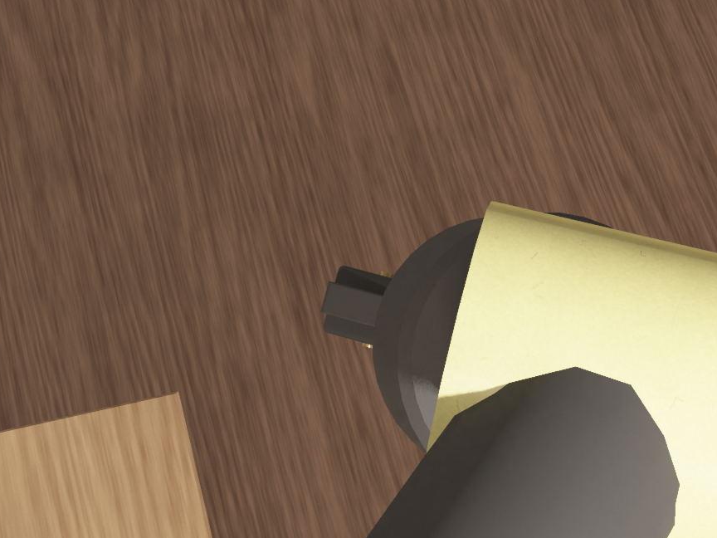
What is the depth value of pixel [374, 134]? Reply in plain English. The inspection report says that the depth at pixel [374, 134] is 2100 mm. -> The depth is 2100 mm.
